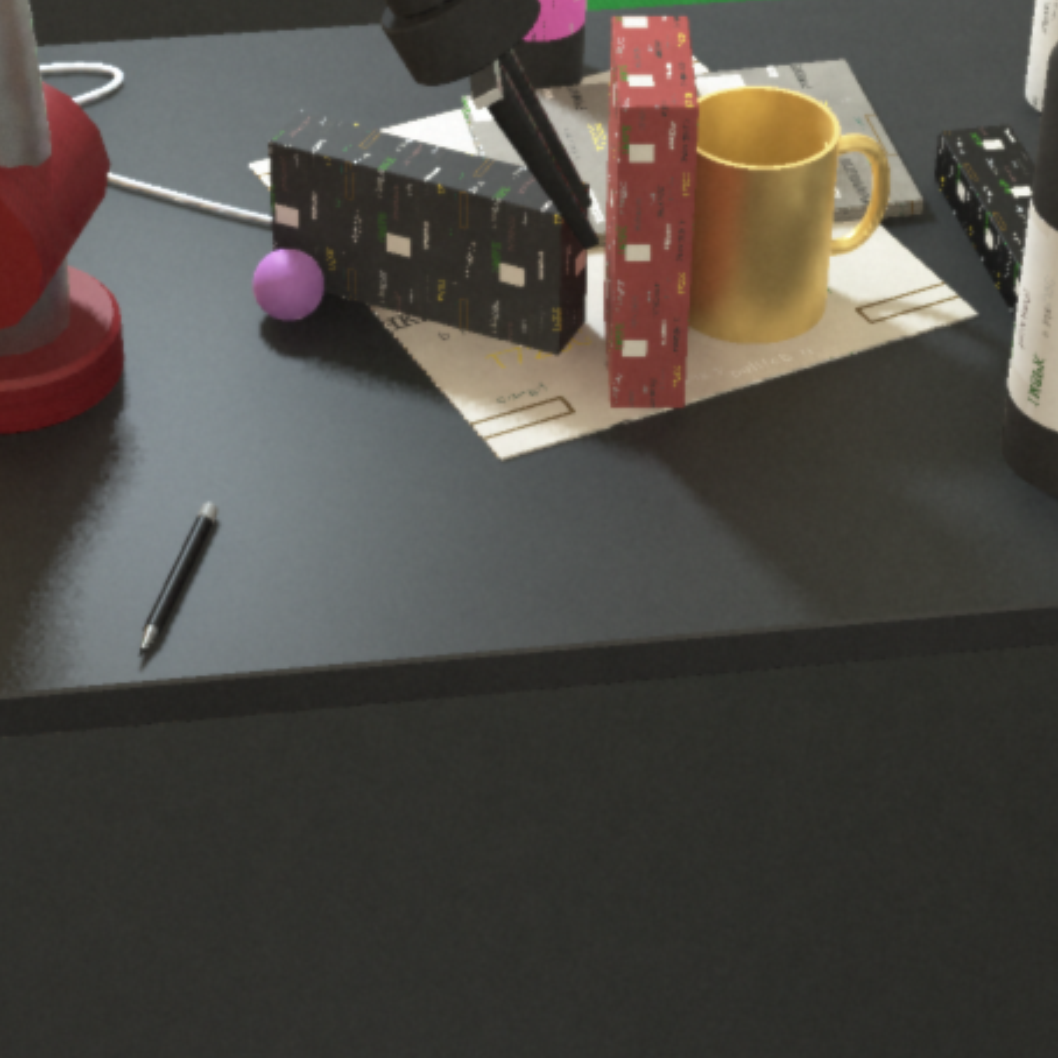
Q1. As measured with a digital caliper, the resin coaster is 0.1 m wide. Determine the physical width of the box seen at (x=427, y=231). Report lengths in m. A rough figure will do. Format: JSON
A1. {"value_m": 0.1}

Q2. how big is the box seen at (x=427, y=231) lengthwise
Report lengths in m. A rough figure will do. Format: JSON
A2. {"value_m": 0.2}

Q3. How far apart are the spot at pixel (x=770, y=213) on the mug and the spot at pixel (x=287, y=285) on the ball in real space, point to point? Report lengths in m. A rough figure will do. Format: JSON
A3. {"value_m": 0.3}

